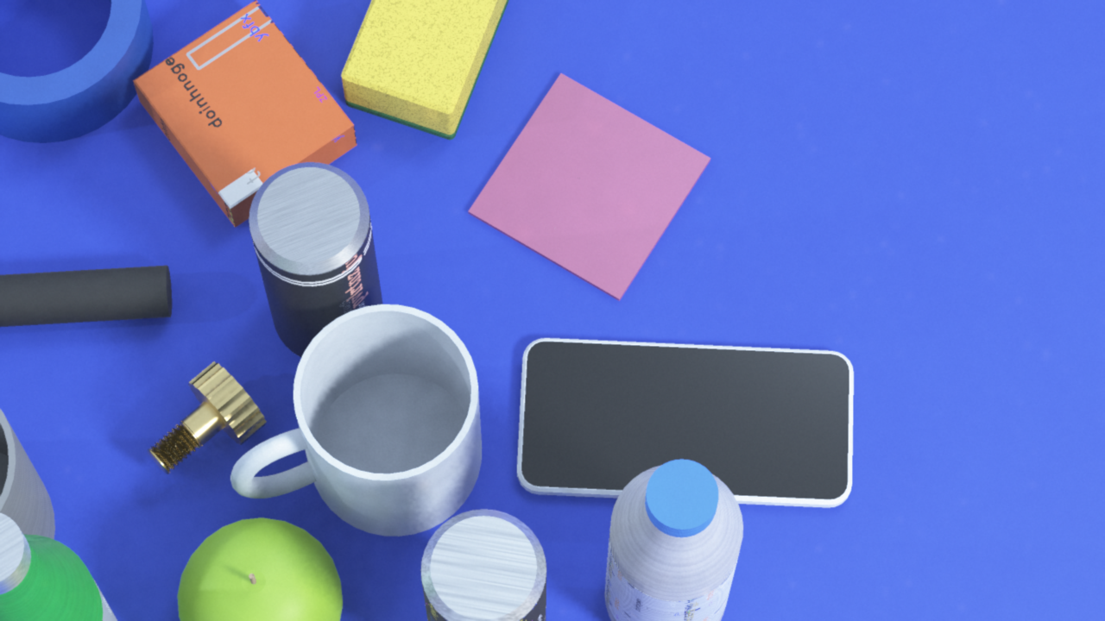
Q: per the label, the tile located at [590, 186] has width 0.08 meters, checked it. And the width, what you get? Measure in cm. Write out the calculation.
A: True span = 8.0 cm (from the question)
Answer: 8.0 cm
